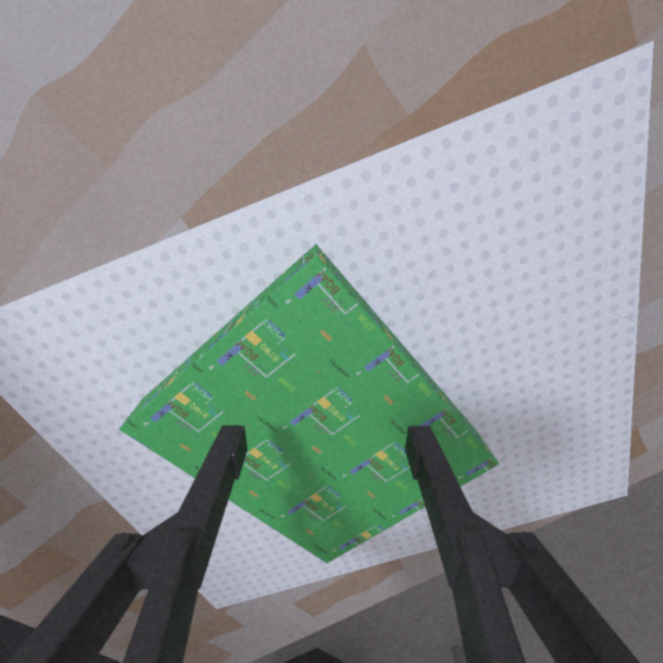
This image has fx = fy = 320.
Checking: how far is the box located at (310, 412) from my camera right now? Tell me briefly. The camera is separated from the box located at (310, 412) by 170 mm.
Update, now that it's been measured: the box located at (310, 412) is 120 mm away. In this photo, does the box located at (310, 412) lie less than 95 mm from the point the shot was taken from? no
